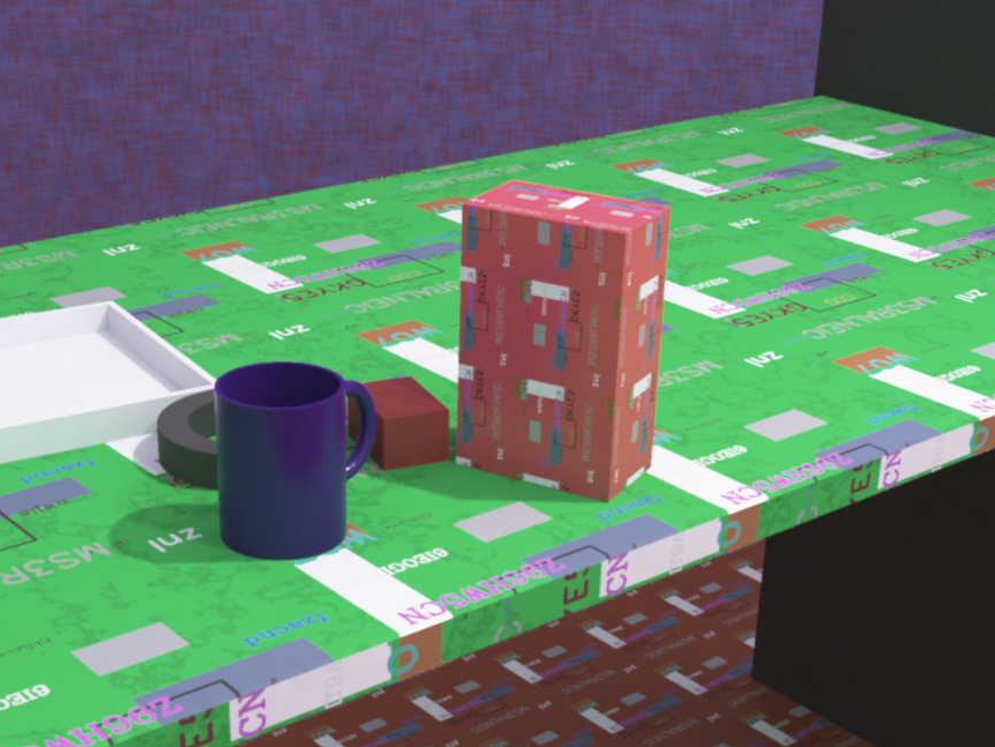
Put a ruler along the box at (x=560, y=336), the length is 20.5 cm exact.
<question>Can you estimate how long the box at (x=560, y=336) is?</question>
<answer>20.5 cm</answer>
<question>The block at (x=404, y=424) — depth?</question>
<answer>127.2 cm</answer>
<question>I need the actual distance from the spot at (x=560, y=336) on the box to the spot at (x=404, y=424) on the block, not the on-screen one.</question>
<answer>13.5 cm</answer>
